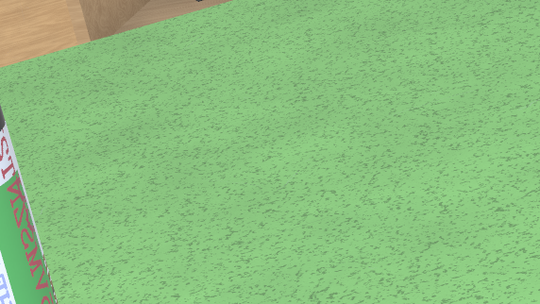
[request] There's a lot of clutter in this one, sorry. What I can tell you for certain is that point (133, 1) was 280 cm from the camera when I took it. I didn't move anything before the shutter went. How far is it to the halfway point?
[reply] That would be 140 cm.
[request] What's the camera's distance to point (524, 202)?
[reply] That's 127.3 cm.
